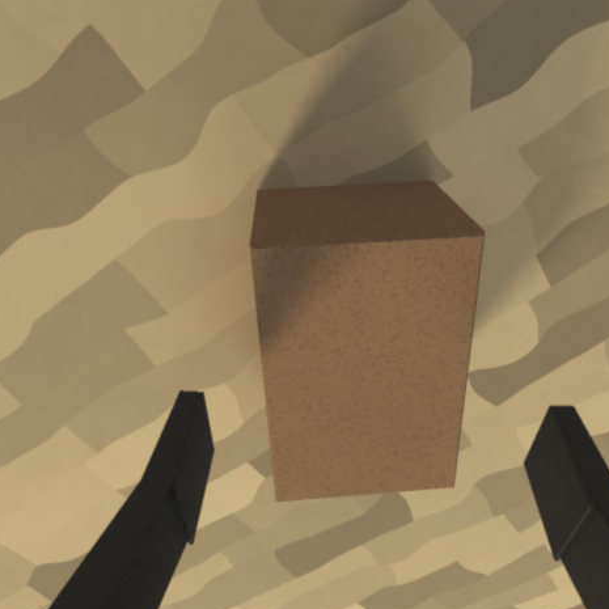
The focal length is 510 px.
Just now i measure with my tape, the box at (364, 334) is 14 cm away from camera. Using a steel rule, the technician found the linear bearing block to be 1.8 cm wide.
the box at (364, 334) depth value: 14 cm.
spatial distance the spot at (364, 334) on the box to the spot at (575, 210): 10 cm.
